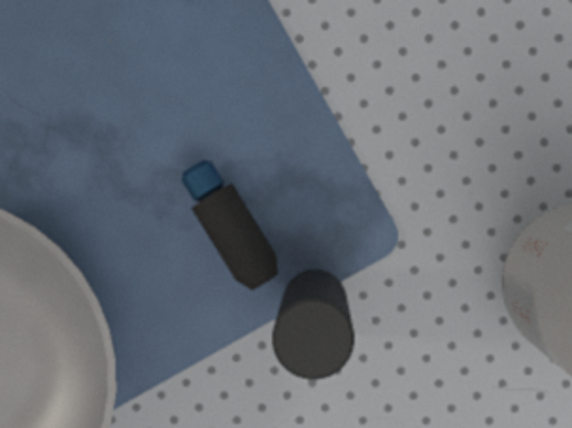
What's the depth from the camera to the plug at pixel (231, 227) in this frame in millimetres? About 326mm
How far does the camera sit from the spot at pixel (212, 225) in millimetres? About 327mm
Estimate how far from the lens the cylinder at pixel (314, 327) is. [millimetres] About 266mm
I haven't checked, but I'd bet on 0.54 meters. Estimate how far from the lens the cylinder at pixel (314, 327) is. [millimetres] About 266mm
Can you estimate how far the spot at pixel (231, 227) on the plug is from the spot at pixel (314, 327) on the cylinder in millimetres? About 74mm
